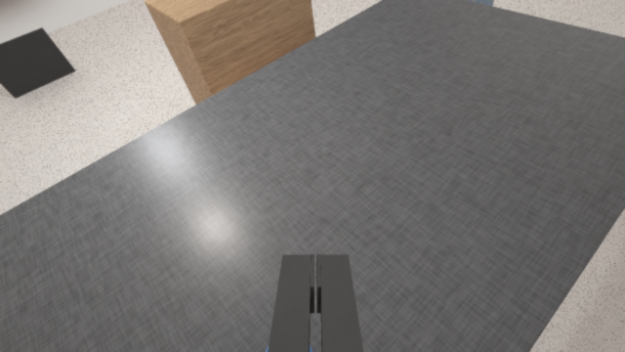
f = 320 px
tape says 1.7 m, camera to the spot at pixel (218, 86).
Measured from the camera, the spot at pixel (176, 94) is 2.322 m away.
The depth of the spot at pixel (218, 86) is 1.7 m.
